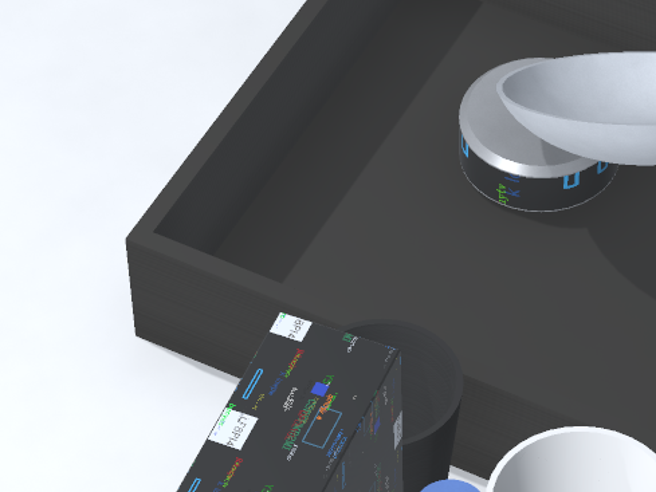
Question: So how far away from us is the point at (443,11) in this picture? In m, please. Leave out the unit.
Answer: 1.94

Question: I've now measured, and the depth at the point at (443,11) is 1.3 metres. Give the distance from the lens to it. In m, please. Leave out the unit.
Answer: 1.3

